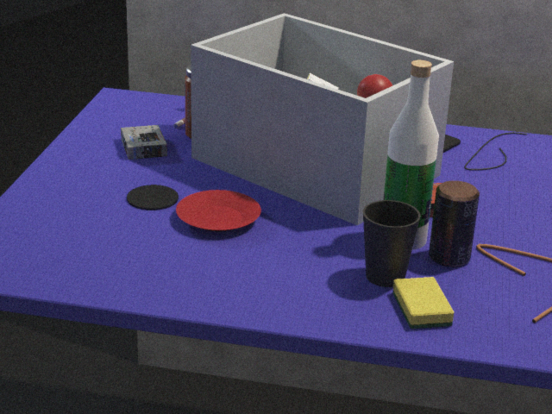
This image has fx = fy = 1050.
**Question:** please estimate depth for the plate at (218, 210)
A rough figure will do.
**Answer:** 1.8 meters.

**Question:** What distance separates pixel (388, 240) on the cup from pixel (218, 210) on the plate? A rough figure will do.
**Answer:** I'd say 0.4 meters.

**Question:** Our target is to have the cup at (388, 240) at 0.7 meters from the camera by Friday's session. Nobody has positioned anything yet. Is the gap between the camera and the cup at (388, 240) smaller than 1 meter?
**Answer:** No

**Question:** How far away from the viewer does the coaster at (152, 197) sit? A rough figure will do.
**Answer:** It's 1.8 meters away.

